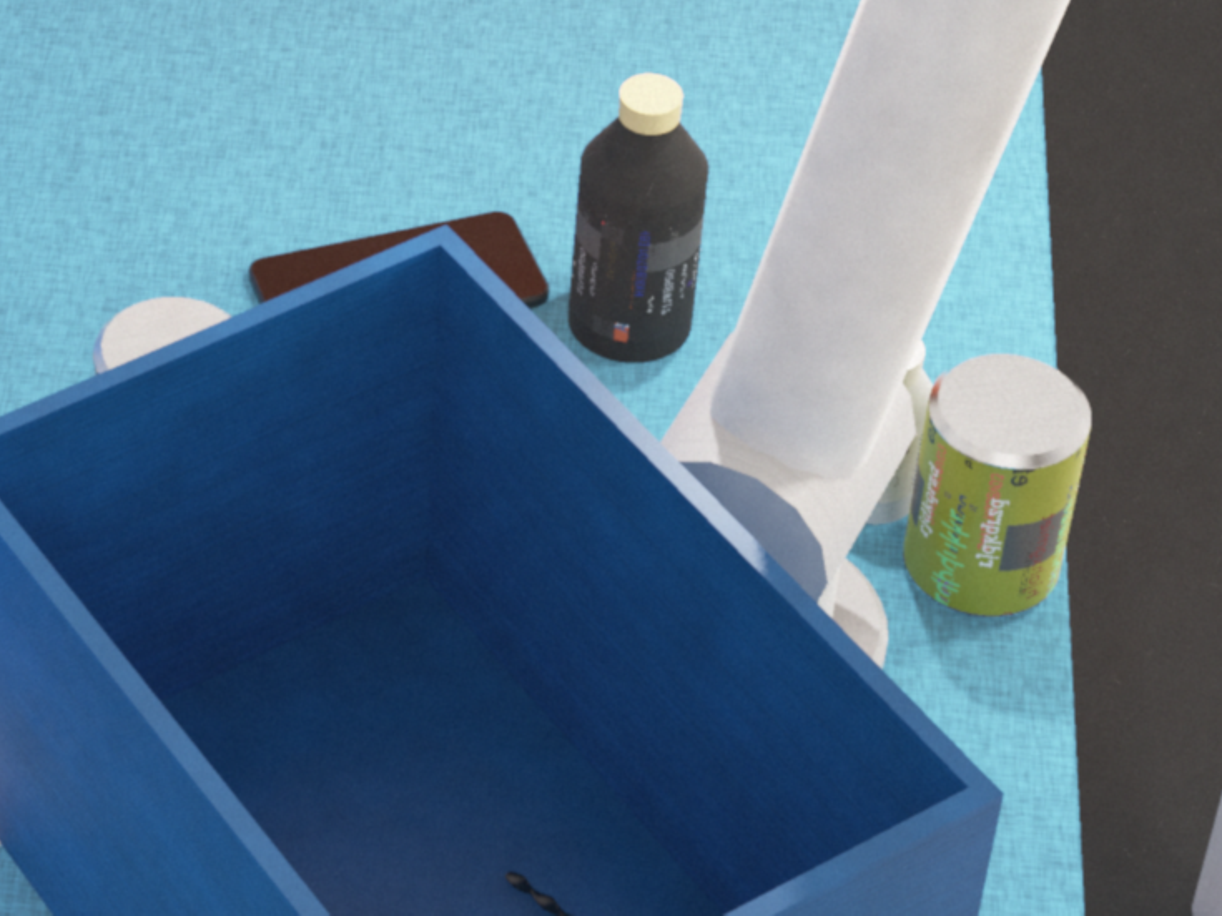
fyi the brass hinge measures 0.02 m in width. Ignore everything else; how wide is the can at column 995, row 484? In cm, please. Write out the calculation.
Depth ≈ 182.0 cm
Edge pixels: (916, 470), (1072, 501)
Apparent span = √((1072 - 916)² + (501 - 470)²) = 159 px
Focal length ≈ 3940 px
Real span = depth × apparent span / focal length = 182.0 × 159 / 3940 = 7.3 cm
